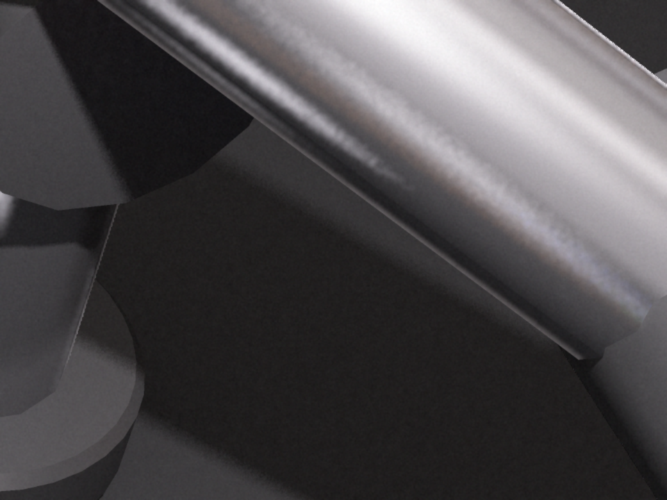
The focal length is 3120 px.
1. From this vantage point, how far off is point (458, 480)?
Its depth is about 1116 millimetres.
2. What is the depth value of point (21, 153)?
About 914 millimetres.
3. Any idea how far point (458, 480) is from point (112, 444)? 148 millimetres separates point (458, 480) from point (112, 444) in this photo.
Using the given value, 148 millimetres.
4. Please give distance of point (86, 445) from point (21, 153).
It comes to 150 millimetres.
